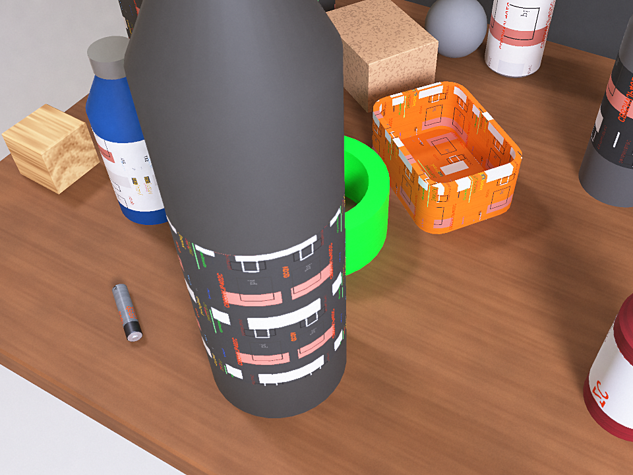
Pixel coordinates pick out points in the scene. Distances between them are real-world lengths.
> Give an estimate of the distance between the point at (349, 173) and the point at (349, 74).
5.3in.
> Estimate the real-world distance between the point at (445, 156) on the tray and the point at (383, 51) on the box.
4.2in.
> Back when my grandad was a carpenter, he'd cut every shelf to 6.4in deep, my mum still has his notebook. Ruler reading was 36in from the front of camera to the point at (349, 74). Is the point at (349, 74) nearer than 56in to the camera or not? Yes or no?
Yes.
